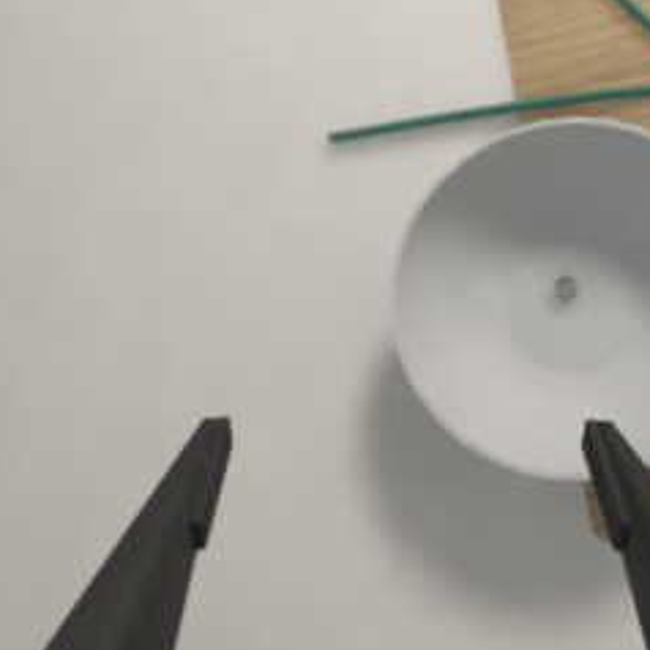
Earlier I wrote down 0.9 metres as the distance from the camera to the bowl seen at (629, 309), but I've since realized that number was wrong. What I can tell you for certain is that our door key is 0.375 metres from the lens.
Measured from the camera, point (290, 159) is 0.517 metres away.
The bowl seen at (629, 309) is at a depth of 0.415 metres.
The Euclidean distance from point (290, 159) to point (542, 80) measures 0.173 metres.
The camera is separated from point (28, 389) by 0.569 metres.
